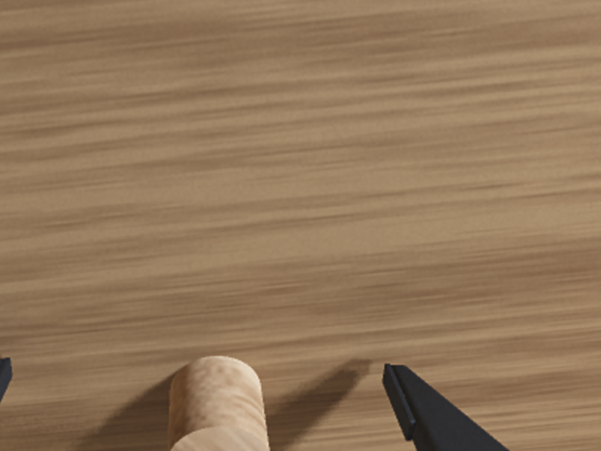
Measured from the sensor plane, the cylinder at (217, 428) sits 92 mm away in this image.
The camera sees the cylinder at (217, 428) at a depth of 92 mm.
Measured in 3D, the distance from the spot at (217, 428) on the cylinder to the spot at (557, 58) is 71 mm.
